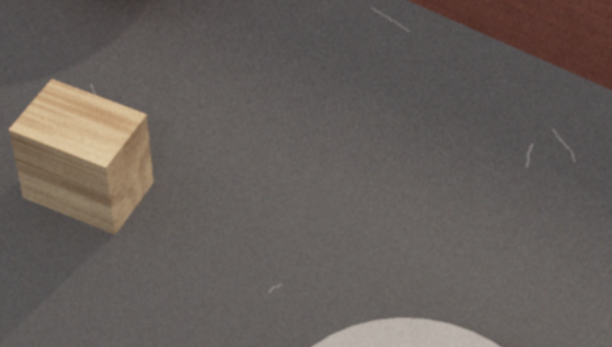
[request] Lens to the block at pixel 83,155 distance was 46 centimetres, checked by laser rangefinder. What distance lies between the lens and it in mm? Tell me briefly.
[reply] The camera is 460 millimeters from the block at pixel 83,155.
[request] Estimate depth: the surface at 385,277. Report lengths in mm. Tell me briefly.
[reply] 472 millimeters from the camera.
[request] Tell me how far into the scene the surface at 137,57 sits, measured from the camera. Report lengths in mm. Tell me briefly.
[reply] That's 538 millimeters.
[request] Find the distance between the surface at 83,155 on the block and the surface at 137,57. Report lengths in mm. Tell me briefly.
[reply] Straight line: 87 millimeters.
